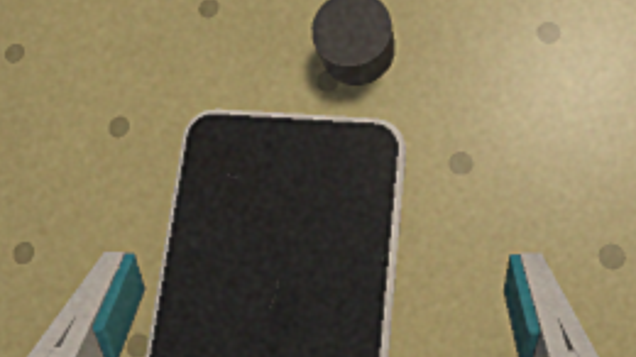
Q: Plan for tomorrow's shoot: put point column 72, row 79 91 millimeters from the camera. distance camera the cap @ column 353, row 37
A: around 195 millimeters
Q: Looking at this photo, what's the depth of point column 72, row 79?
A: around 229 millimeters
